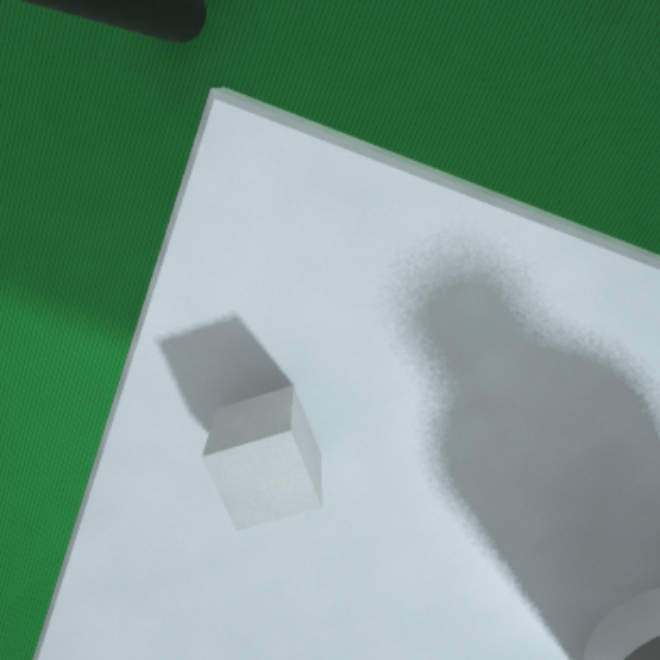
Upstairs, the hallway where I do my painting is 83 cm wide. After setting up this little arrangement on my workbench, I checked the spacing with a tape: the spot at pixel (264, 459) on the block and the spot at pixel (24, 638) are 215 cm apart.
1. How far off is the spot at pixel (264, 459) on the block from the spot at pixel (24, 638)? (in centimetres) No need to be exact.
215
